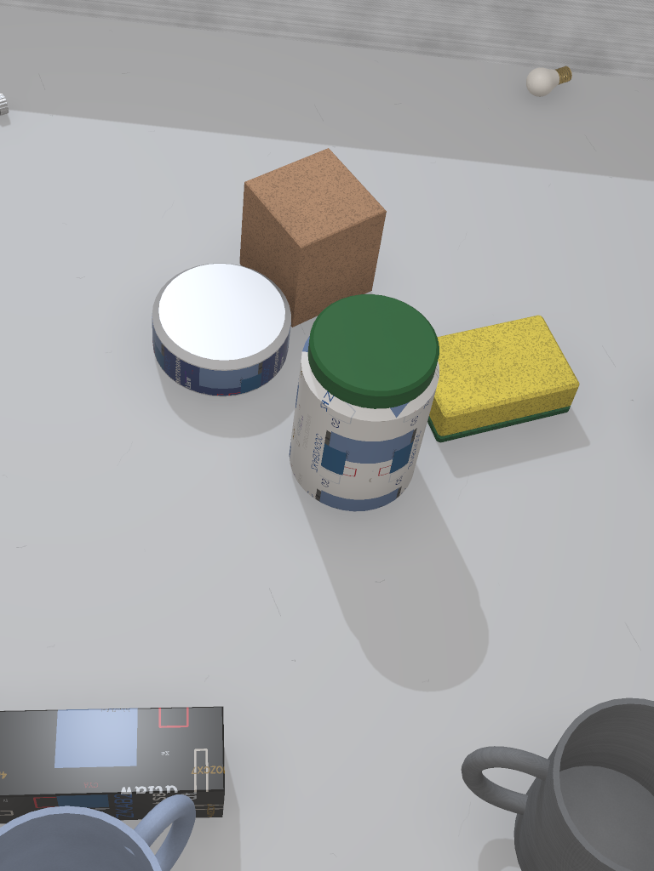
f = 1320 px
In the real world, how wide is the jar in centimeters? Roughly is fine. 7 cm
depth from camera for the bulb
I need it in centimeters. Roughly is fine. 98 cm
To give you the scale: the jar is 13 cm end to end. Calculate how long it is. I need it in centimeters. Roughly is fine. 13 cm
